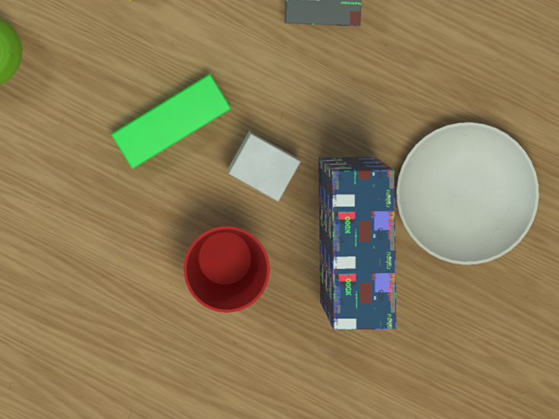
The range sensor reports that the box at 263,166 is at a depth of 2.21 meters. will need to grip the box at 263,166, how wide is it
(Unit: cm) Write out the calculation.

Distance from the camera ≈ 221.0 cm (your figure)
Edges: (237, 151), (289, 180)
Apparent size = √((289 - 237)² + (180 - 151)²) = 60 px
Focal length ≈ 2110 px
Actual size = distance from the camera × apparent size / focal length = 221.0 × 60 / 2110 = 6.3 cm
